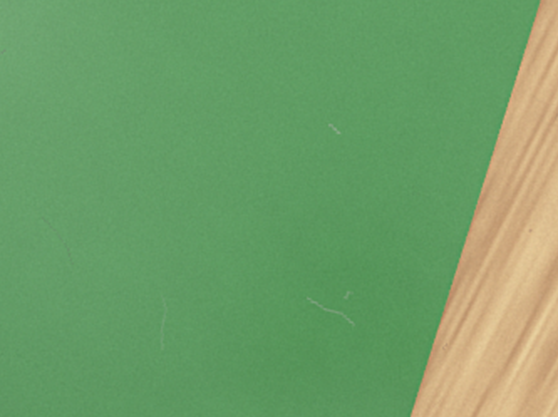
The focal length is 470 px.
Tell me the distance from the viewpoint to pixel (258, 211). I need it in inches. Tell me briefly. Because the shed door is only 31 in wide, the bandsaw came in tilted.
Measured from the camera, pixel (258, 211) is 6.4 in away.
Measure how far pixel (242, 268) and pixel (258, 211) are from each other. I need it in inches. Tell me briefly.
The distance from pixel (242, 268) to pixel (258, 211) is 0.8 in.
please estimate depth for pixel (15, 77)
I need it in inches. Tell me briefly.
The camera is separated from pixel (15, 77) by 6.8 in.
